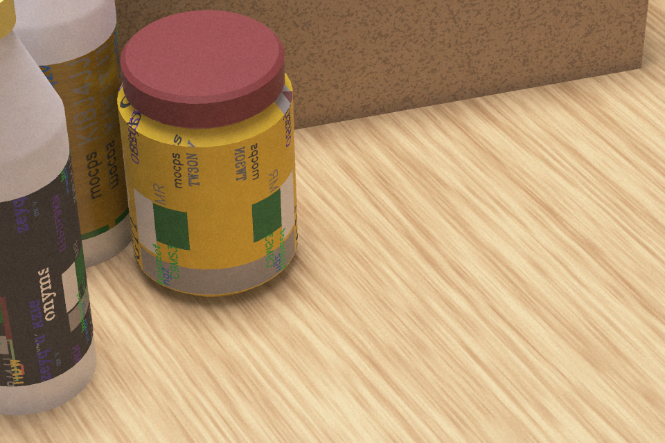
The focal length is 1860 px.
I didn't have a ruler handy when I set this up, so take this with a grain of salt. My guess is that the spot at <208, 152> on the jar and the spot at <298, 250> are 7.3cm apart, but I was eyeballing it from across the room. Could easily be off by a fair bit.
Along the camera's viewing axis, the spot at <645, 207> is 78.9cm out.
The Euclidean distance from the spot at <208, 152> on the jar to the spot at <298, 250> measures 9cm.
